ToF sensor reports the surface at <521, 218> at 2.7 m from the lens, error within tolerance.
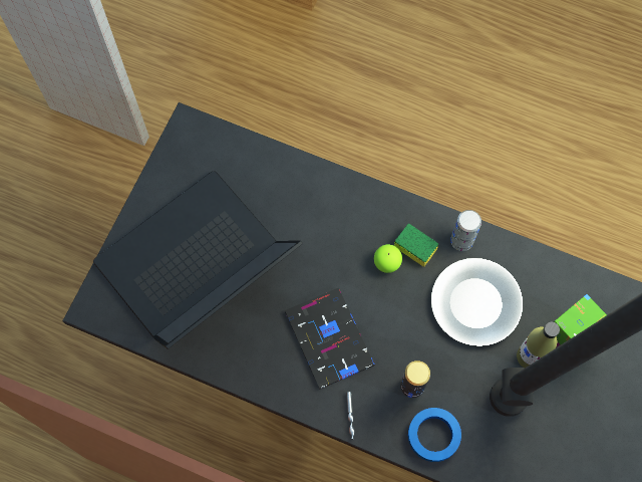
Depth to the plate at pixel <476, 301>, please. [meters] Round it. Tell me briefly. 2 m.
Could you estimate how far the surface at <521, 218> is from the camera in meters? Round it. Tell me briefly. From what you told me, 2.7 m.
